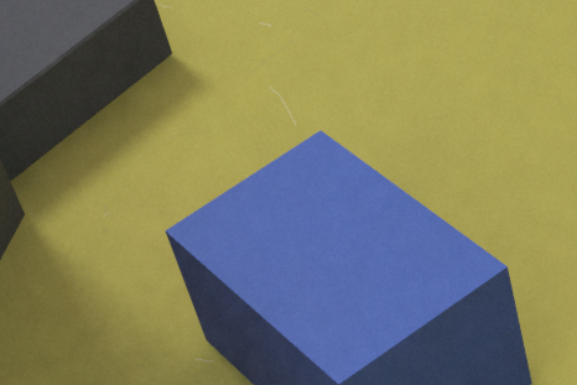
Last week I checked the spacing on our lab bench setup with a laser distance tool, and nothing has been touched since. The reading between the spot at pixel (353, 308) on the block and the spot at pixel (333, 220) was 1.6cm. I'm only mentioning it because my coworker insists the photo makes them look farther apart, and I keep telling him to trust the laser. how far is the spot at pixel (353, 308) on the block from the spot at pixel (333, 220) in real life 1.6cm.
